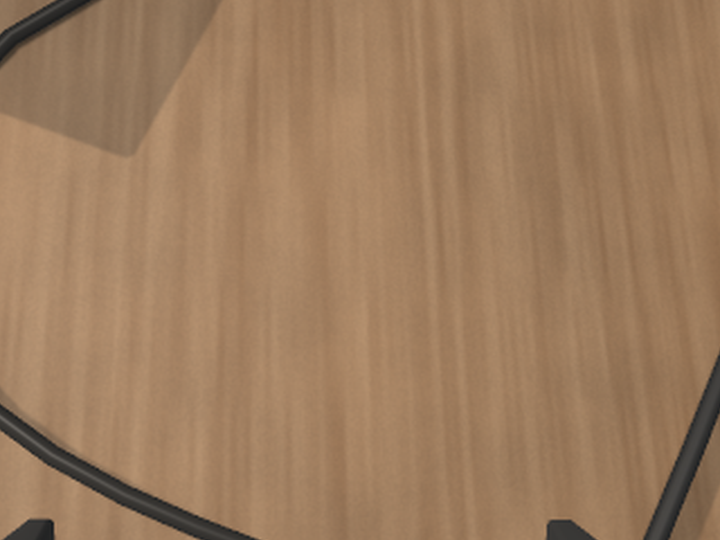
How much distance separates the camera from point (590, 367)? 19 cm
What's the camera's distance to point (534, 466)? 18.2 cm
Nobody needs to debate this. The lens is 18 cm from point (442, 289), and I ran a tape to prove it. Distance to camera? 18 cm
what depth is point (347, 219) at 17.9 cm
